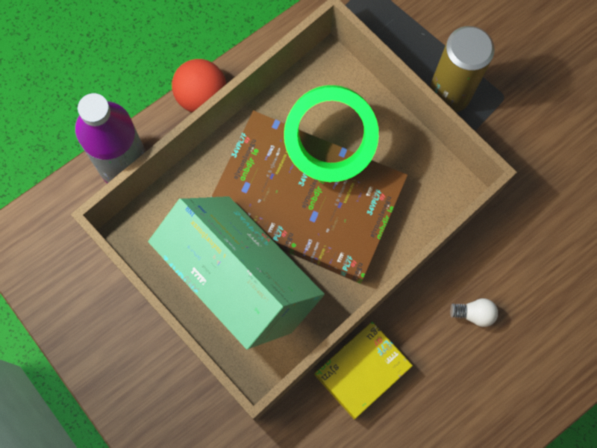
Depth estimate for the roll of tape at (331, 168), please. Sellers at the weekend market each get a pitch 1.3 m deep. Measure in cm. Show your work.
Actual size ≈ 10.3 cm
Edge pixels: (284, 133), (377, 133)
Size in pixels = 377 − 284 = 93 px
Focal length ≈ 880 px
Depth = focal length × actual size ÷ size in pixels = 880 × 10.3 ÷ 93 = 97.5 cm
